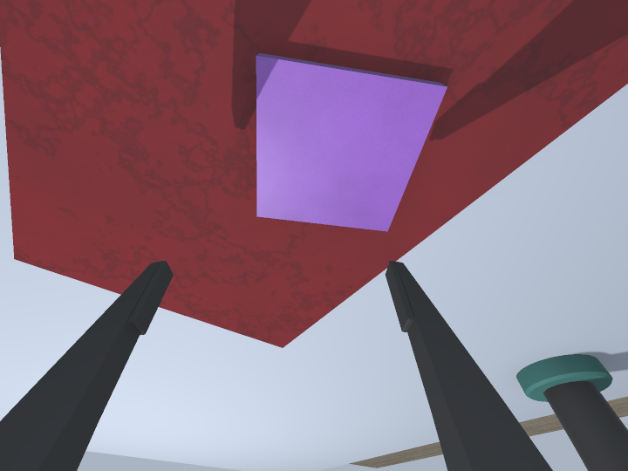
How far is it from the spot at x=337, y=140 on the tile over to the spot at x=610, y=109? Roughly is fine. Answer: 0.14 m.
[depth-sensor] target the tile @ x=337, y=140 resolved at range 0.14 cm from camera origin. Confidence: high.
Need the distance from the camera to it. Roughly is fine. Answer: About 0.14 m, going by the photo. Is 0.14 cm a typo?
